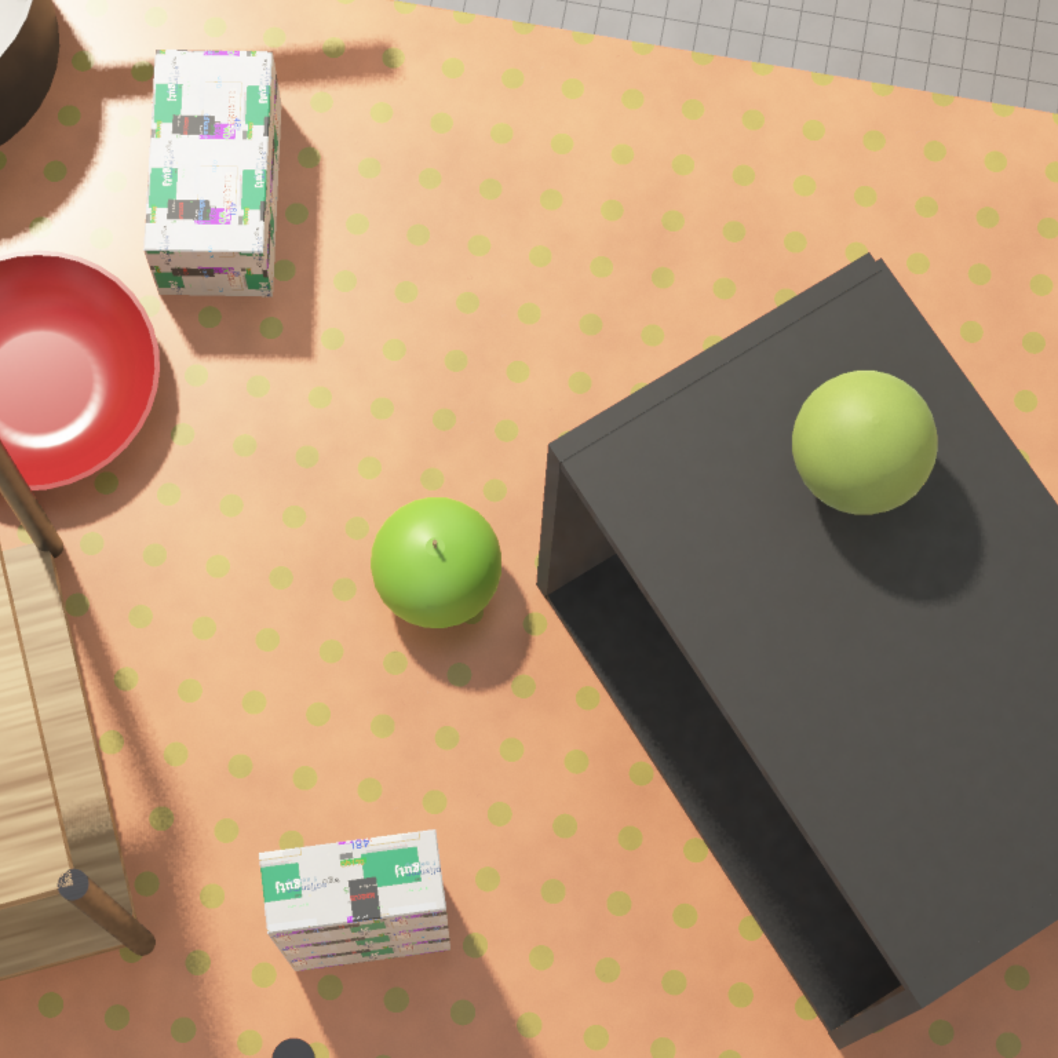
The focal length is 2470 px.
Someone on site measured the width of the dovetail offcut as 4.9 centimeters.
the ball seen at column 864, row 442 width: 6.5 centimeters
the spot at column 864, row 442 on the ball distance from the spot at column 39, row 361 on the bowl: 56.8 centimeters
